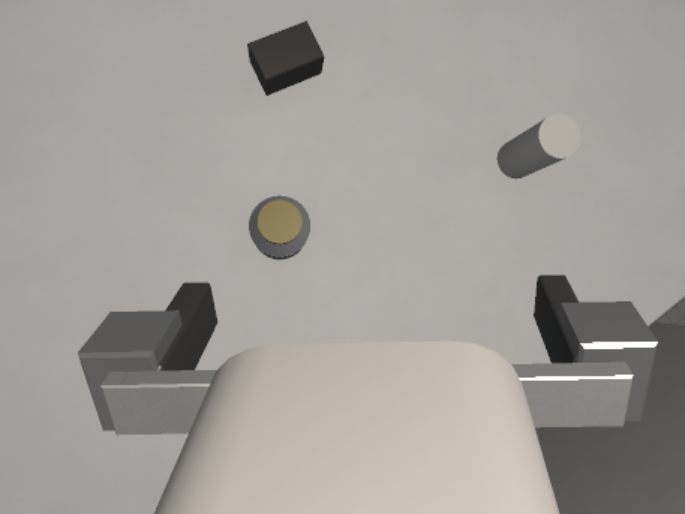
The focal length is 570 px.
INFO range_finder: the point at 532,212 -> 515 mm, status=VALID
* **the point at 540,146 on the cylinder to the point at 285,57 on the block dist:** 214 mm
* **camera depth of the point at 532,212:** 515 mm
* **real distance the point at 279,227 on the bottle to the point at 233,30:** 206 mm
